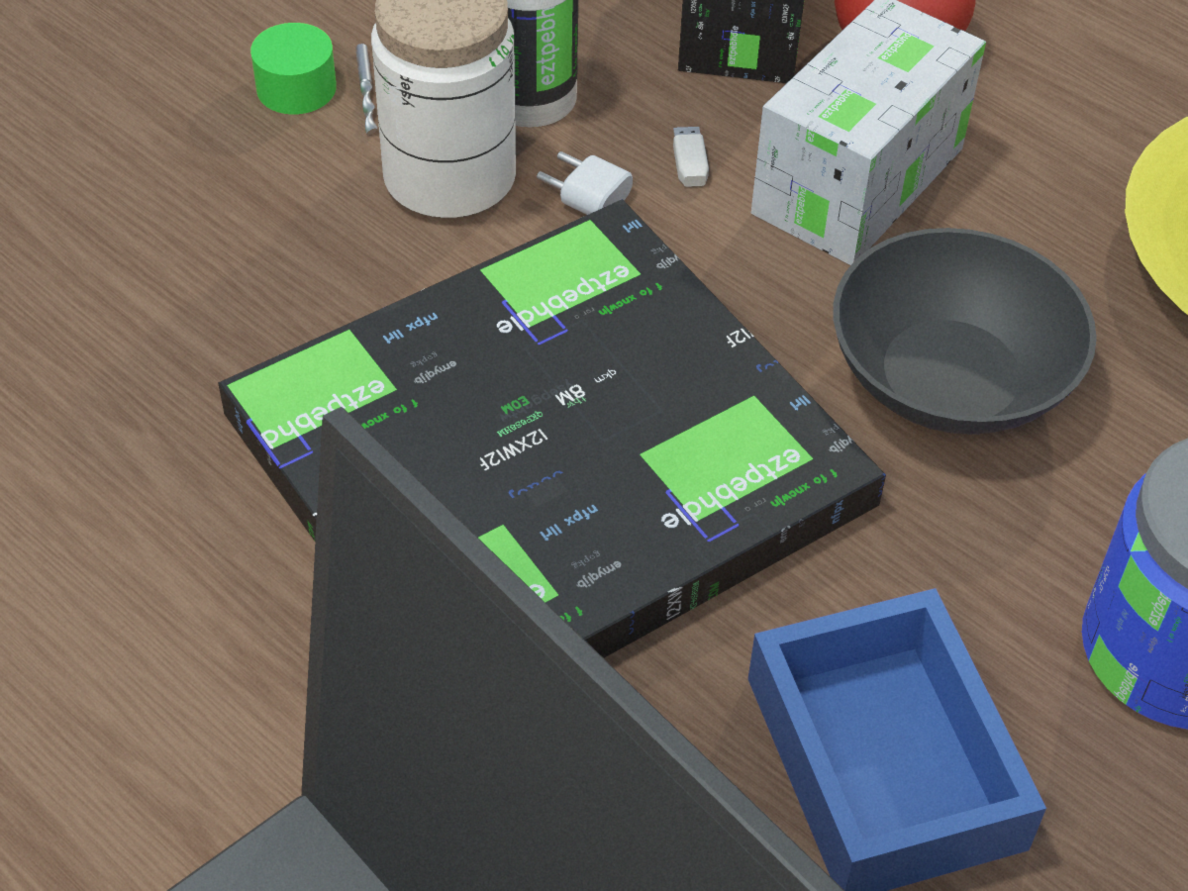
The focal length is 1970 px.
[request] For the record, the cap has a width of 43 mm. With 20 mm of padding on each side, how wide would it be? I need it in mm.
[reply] That comes to 83 mm.
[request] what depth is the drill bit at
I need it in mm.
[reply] In camera coordinates, the drill bit has a depth of 1098 mm.
